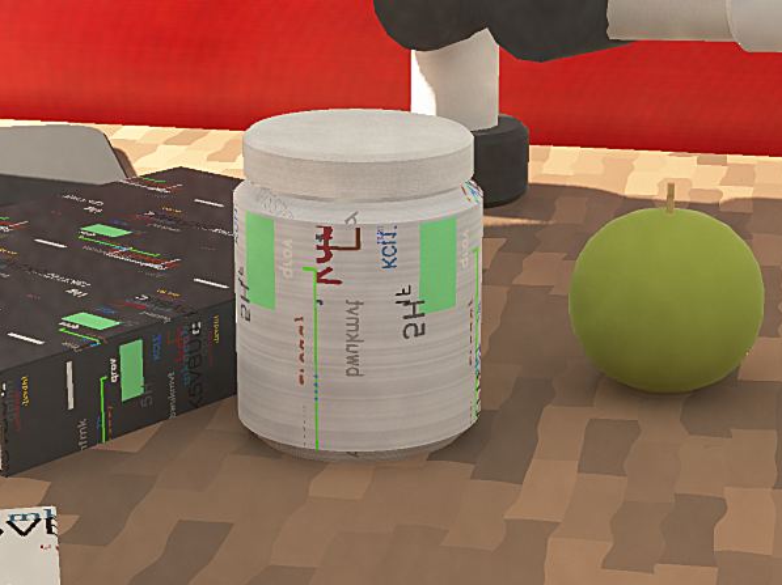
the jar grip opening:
7.6 centimetres
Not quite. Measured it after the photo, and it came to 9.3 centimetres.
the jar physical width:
9.3 centimetres
